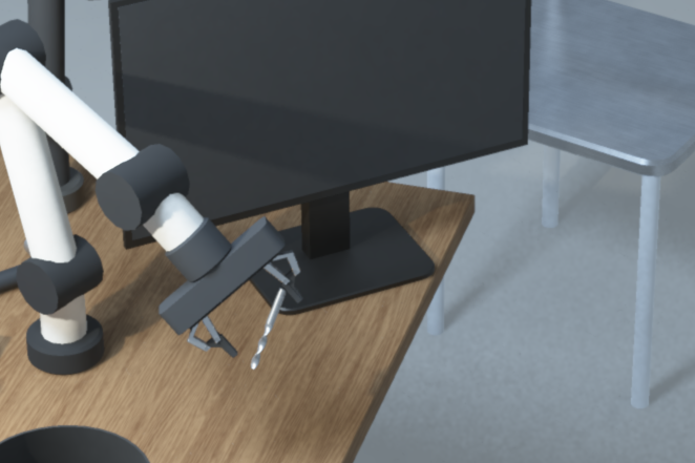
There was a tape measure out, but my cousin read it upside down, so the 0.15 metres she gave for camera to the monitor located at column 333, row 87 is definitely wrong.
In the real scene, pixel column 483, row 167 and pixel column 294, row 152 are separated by 1.73 metres, point to point.
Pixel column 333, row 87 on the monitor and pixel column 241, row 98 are 0.12 metres apart.
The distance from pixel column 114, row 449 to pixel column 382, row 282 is 0.54 metres.
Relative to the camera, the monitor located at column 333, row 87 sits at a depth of 3.52 metres.
